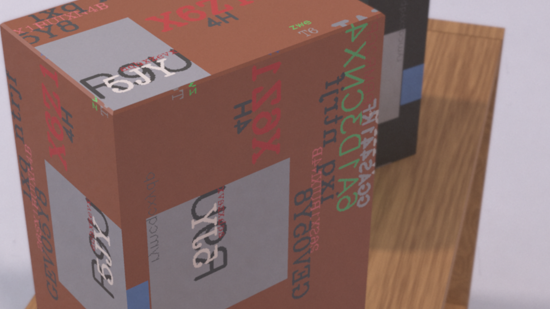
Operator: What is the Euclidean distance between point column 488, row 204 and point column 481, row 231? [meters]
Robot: Straight line: 0.037 meters.
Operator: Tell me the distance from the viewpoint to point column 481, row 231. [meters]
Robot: I'd estimate 0.907 meters.
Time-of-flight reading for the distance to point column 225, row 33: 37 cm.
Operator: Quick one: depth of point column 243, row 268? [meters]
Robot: The depth is 0.396 meters.
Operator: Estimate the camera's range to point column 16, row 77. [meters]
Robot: 0.379 meters.
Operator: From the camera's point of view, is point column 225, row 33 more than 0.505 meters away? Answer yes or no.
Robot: no
